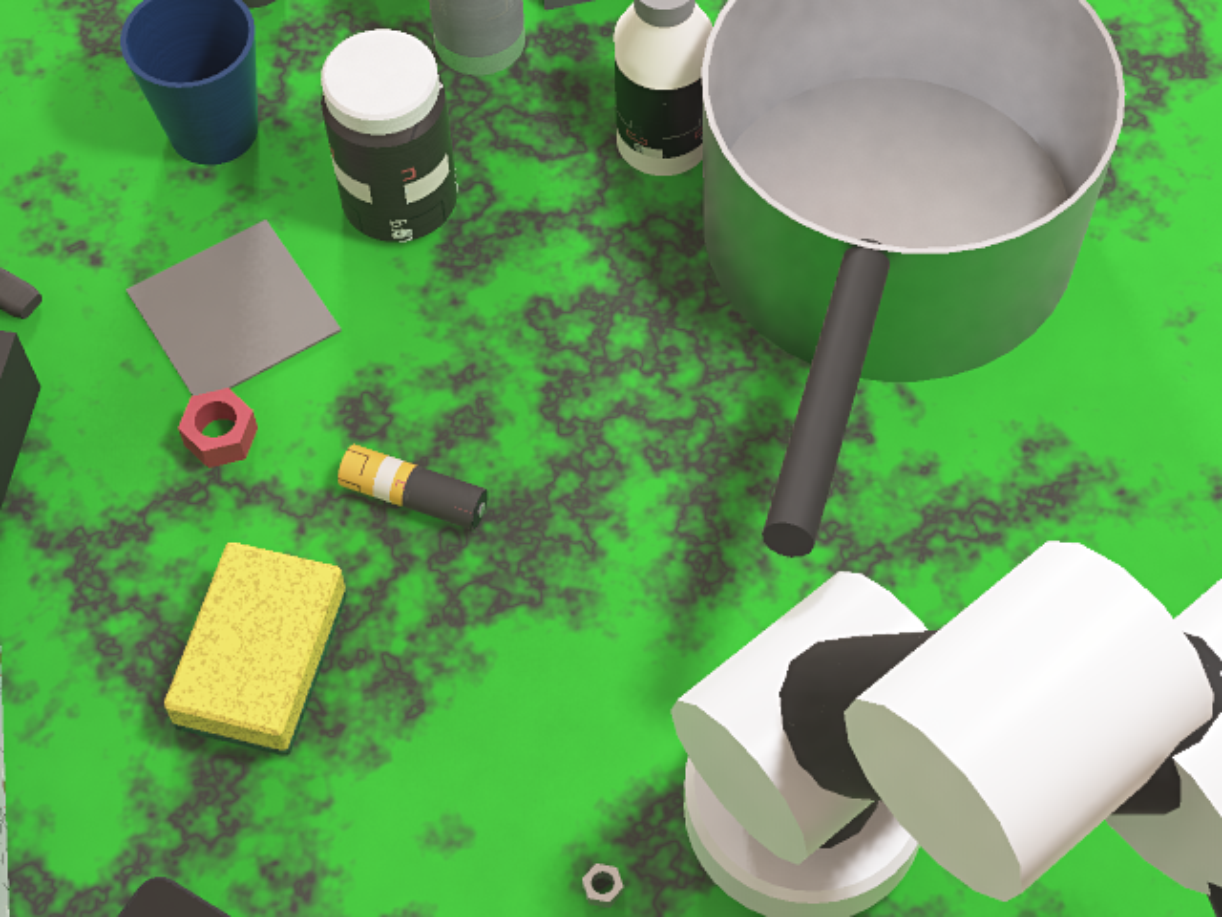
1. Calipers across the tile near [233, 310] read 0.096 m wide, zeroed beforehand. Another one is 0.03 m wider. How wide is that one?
That comes to 0.126 m.
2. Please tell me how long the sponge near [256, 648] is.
0.107 m.
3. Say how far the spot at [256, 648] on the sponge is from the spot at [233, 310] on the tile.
I get 0.244 m.
